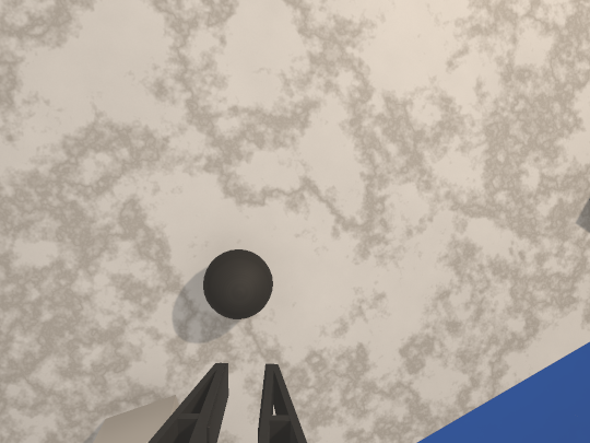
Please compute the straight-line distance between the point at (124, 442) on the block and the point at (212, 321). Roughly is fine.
8 centimetres

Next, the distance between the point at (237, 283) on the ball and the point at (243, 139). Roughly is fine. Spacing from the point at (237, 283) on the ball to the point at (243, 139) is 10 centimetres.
10 centimetres

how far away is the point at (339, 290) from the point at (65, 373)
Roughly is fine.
20 centimetres

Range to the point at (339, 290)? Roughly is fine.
29 centimetres

